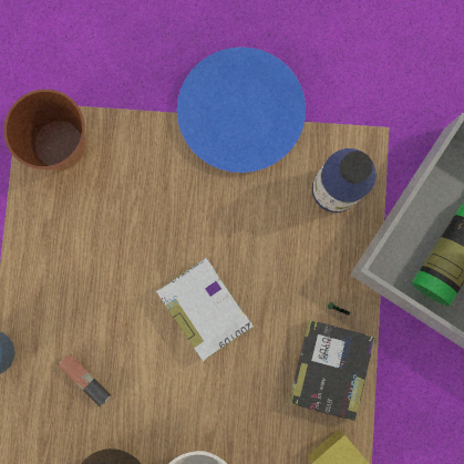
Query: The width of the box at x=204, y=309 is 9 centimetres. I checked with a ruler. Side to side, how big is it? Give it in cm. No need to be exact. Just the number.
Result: 9
